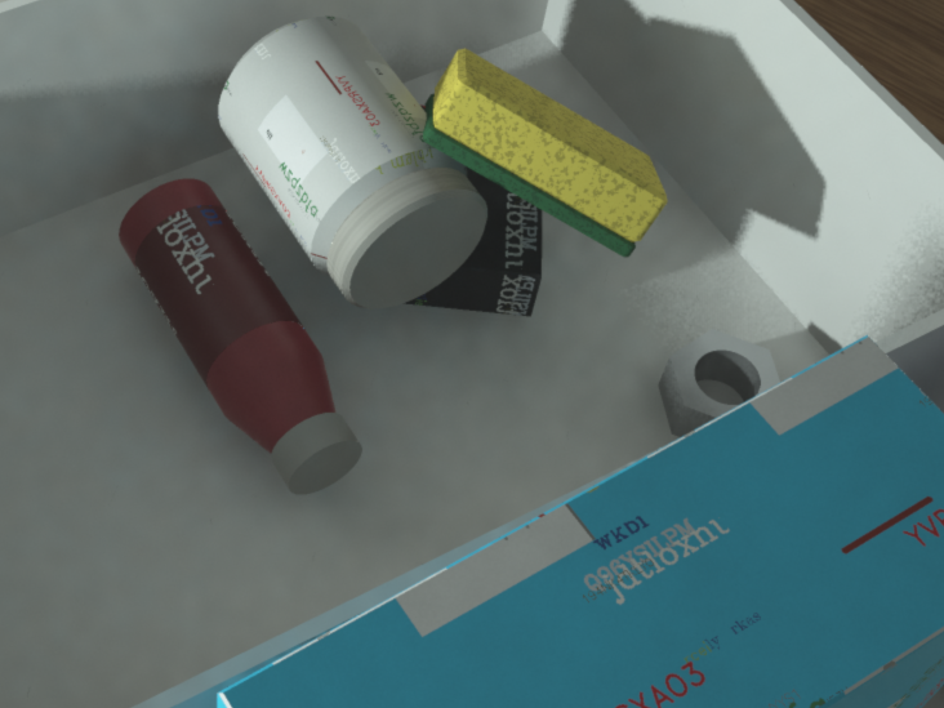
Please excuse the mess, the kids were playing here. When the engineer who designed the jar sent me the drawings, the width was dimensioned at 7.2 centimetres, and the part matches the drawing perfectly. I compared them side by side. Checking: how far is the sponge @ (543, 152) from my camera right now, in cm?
Roughly 61.4 centimetres.

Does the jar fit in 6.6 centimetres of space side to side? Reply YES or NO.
NO.

